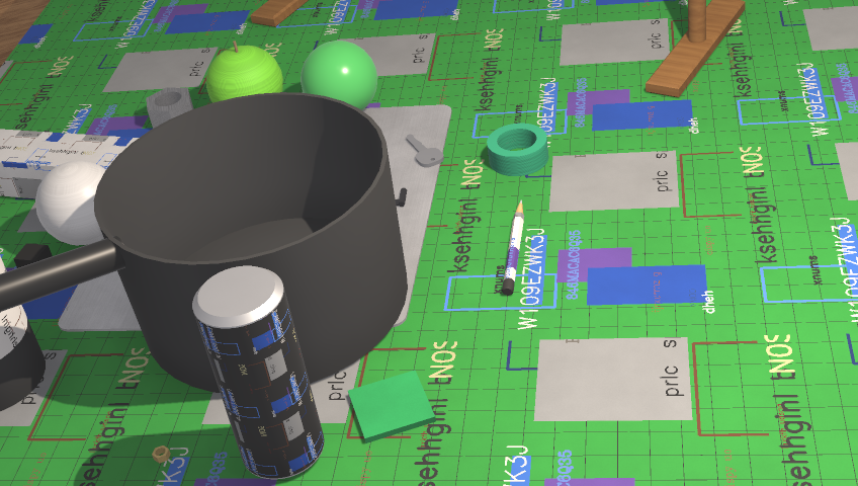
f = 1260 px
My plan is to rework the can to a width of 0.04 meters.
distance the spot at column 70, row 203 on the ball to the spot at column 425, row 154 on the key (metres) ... 0.28
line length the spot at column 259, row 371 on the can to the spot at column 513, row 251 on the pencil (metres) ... 0.26
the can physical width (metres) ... 0.05
